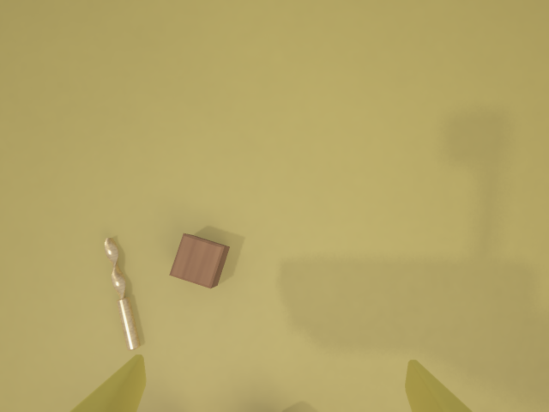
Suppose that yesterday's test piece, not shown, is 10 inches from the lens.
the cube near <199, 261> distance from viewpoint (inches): 9.2
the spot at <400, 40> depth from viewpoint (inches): 10.8
